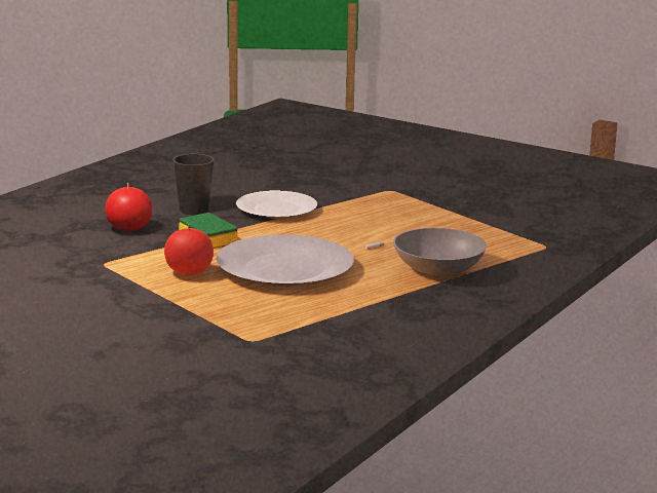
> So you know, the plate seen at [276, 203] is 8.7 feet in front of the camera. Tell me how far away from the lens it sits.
8.7 feet
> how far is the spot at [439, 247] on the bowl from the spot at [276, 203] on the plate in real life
1.2 feet
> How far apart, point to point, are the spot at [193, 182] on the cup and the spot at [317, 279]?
1.4 feet
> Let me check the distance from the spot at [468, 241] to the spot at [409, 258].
0.5 feet
